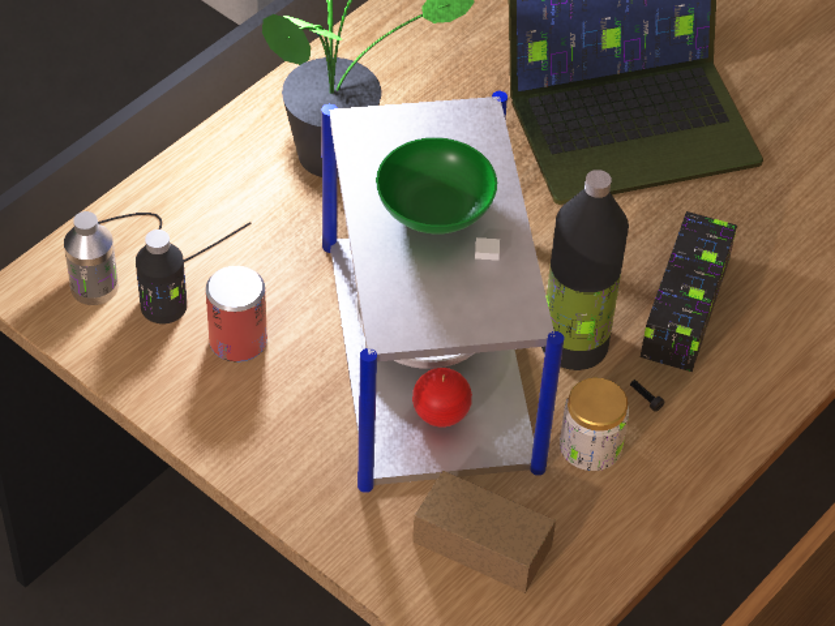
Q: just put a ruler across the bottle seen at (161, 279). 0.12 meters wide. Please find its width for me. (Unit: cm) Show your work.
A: Actual size ≈ 12.0 cm (from the question)
So the width is 12.0 cm.
